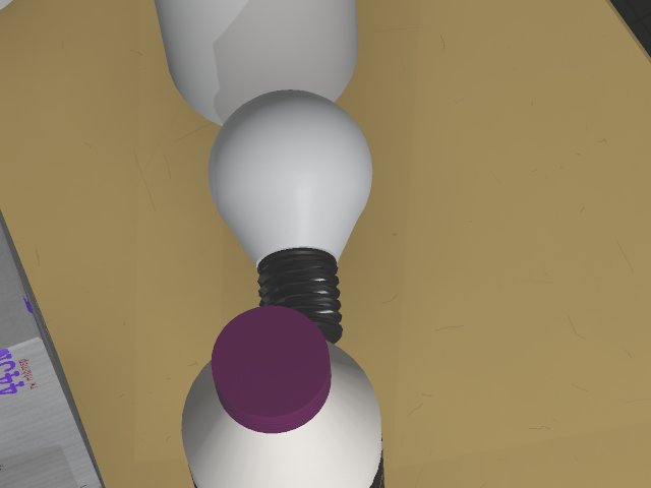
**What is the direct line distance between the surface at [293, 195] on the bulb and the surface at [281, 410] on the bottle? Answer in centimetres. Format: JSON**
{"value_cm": 16}

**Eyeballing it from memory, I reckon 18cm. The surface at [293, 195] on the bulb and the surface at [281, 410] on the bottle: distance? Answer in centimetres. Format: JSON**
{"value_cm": 16}

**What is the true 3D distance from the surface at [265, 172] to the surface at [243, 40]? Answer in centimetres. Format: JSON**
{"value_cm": 4}

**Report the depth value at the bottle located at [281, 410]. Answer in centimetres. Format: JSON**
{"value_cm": 61}

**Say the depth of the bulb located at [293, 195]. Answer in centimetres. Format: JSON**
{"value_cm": 76}

